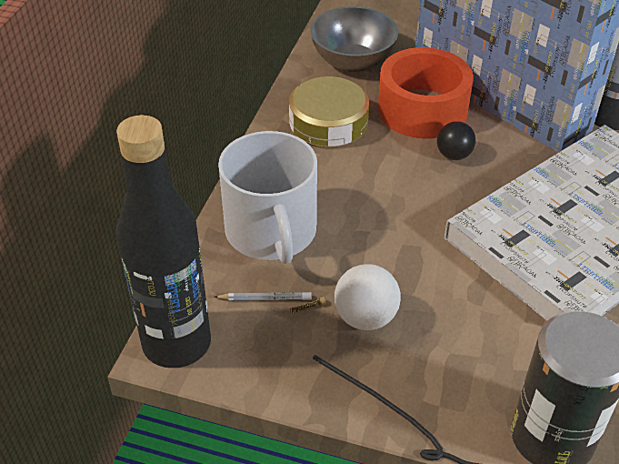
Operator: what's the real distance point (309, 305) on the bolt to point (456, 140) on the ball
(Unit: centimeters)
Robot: 24.6 centimeters
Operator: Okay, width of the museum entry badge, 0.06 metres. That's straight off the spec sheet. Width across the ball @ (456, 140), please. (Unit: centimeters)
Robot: 3.8 centimeters
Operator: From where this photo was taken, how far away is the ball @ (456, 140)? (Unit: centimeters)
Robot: 90.5 centimeters
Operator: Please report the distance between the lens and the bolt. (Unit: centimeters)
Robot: 79.4 centimeters
